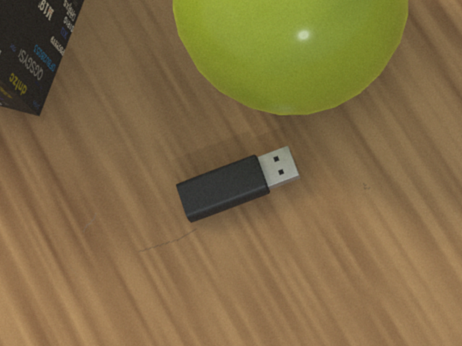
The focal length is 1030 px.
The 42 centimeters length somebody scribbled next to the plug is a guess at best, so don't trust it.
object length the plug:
4.2 centimeters.
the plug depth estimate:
36.6 centimeters.
